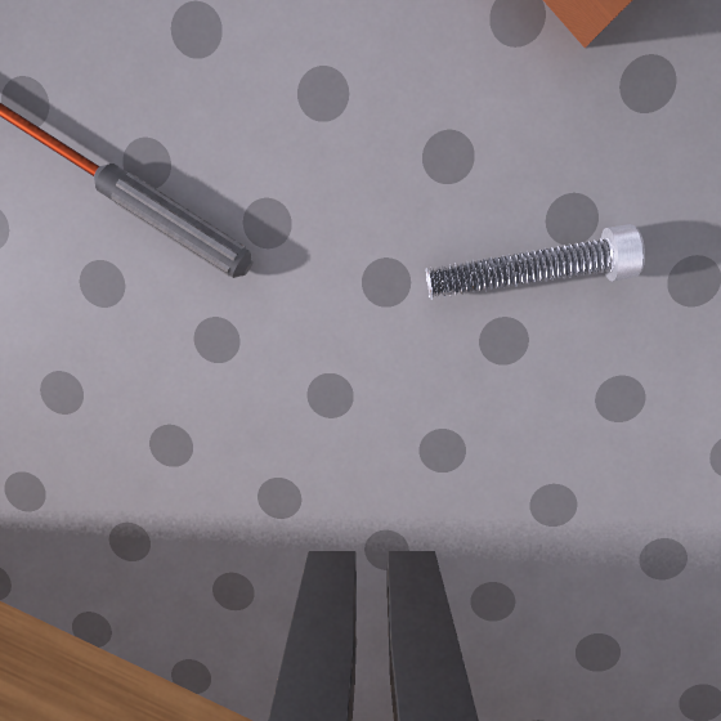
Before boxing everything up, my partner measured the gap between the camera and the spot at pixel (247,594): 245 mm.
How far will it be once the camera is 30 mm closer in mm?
Going by the figure you gave, it's 215 mm.
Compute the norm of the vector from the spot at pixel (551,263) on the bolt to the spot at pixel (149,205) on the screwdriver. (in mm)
As the crow flies, the spot at pixel (551,263) on the bolt to the spot at pixel (149,205) on the screwdriver is 137 mm.
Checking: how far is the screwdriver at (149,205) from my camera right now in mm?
Measured from the camera, the screwdriver at (149,205) is 201 mm away.
